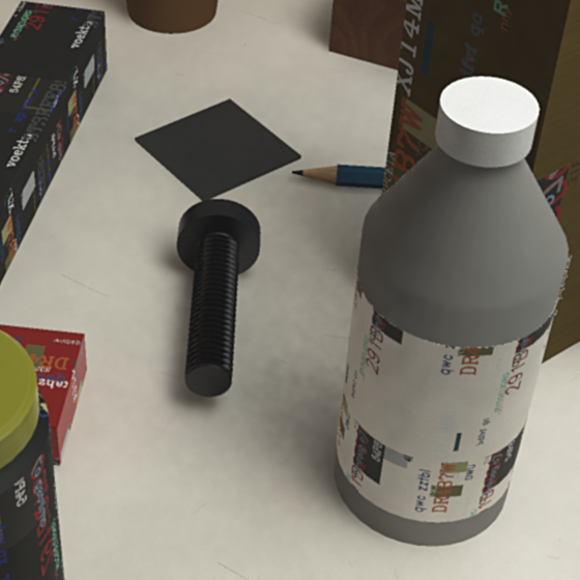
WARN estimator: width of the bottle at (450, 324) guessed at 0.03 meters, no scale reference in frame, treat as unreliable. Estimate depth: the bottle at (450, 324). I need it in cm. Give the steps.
Actual size ~ 6.6 cm
Edges: (356, 286), (548, 334)
Size in the image = sqrt((548 - 356)**2 + (334 - 286)**2) = 198 px
Focal length ~ 1350 px
Depth = focal length * actual size / size in the image = 1350 * 6.6 / 198 = 45.0 cm
